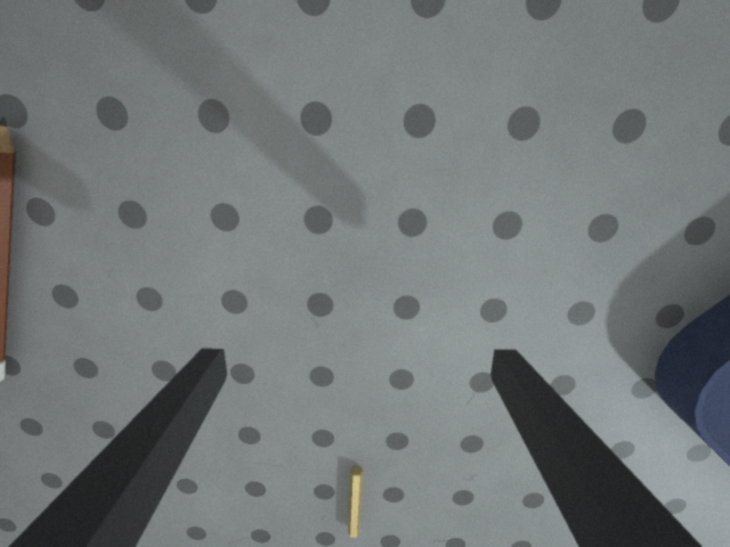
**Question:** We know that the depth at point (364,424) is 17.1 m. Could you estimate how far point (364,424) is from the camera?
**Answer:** About 17.1 cm, going by the photo. Is 17.1 m a typo?

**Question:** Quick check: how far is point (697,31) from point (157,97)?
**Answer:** About 16.9 cm.

